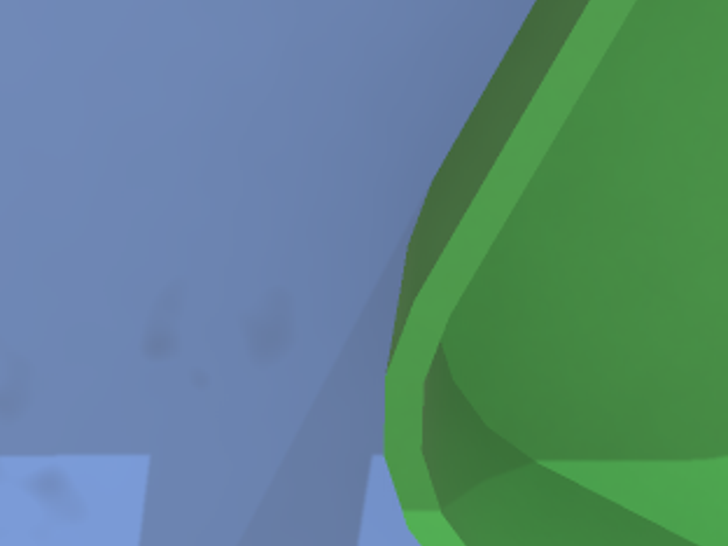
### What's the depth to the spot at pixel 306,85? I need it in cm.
12

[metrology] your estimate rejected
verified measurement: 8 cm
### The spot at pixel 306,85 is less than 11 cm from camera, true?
yep

